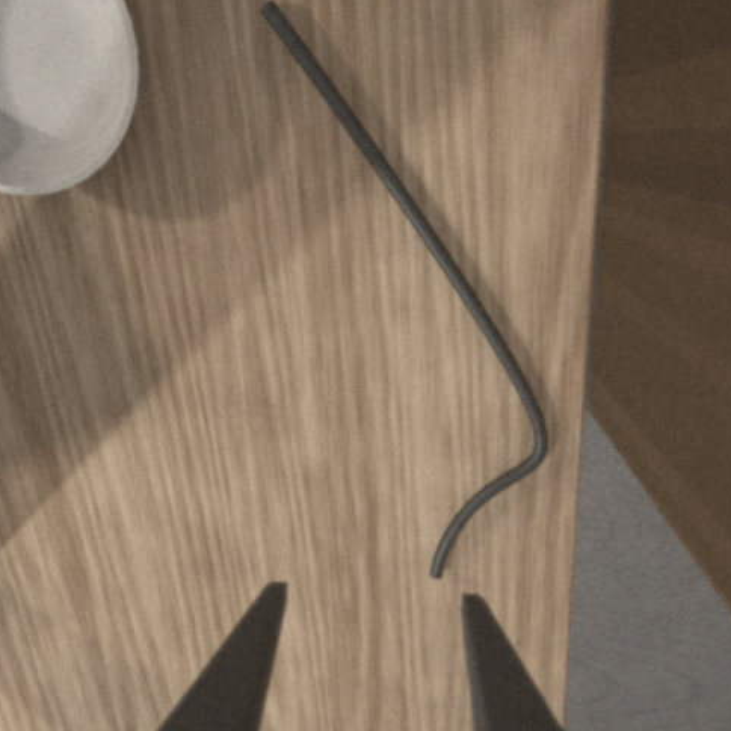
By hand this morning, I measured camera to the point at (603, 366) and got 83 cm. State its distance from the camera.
83 cm
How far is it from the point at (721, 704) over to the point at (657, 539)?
38.3 cm
